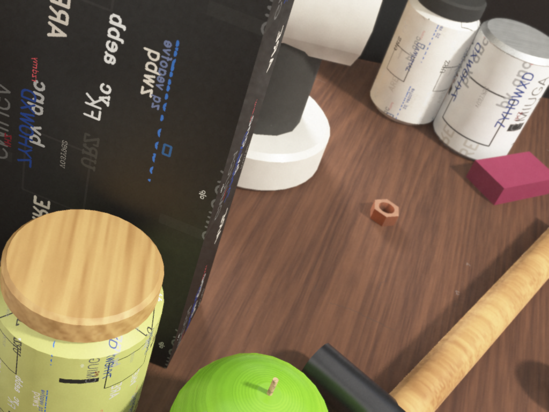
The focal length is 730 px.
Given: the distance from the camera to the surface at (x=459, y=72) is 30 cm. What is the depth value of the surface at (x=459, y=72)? 30 cm
